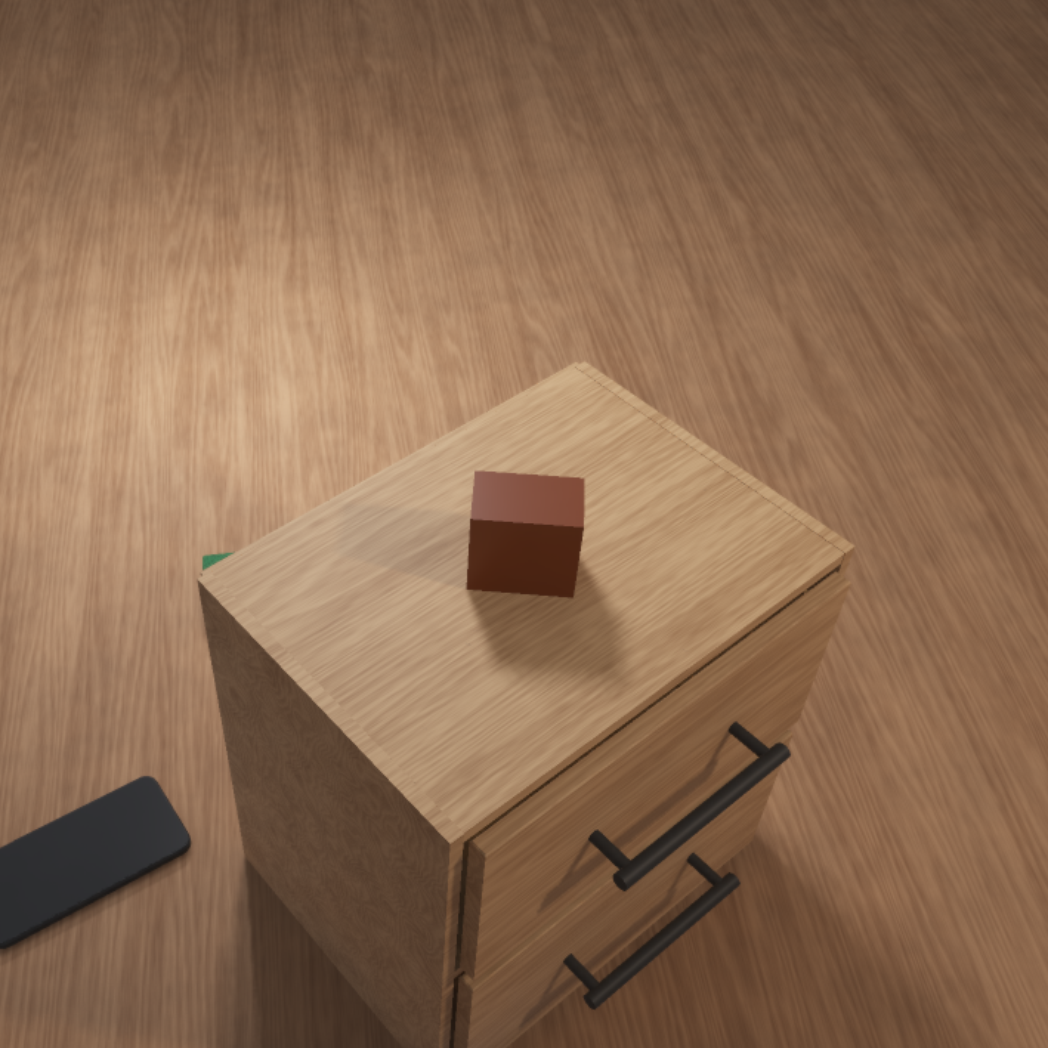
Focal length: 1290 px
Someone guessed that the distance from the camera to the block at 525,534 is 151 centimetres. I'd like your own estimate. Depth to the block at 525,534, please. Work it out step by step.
True size ≈ 6.0 cm
Opposite edges: (471, 530), (581, 538)
Apparent size = √((581 - 471)² + (538 - 530)²) = 110 px
Depth = focal length · true size / apparent size = 1290 · 6.0 / 110 = 70.4 cm
